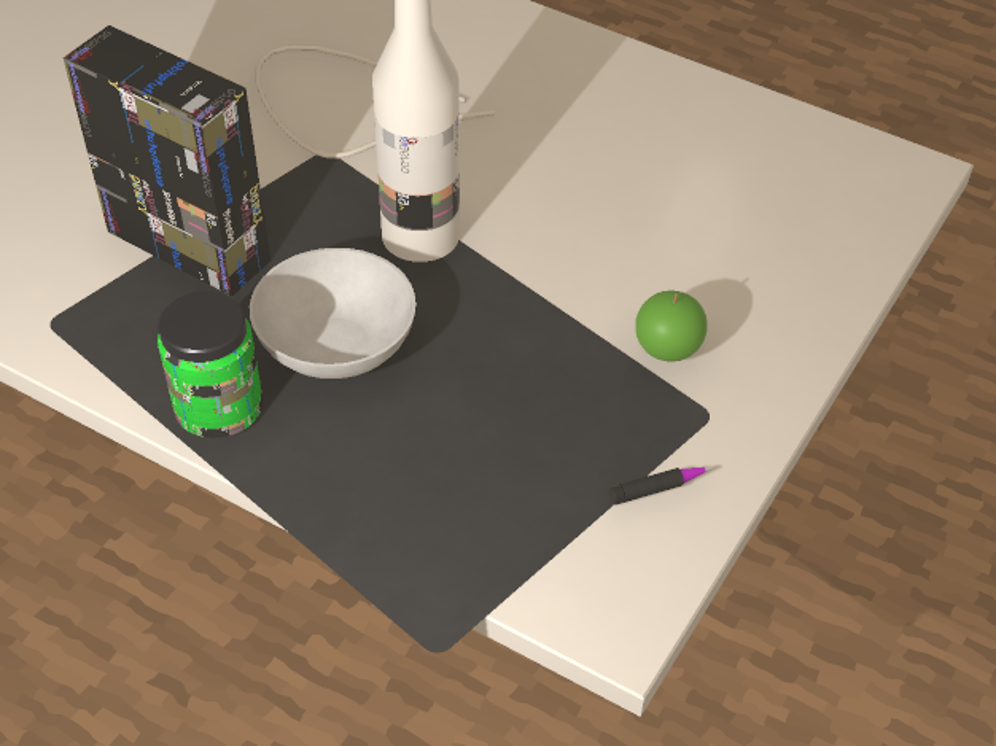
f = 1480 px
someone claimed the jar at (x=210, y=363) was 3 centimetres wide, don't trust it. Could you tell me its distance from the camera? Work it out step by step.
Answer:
True size: about 7.4 cm
Edge pixels: (166, 374), (254, 353)
Size in the image = sqrt((254 - 166)^2 + (374 - 353)^2) = 90 px
Distance from the camera = focal length * true size / size in the image = 1480 * 7.4 / 90 = 121.7 cm
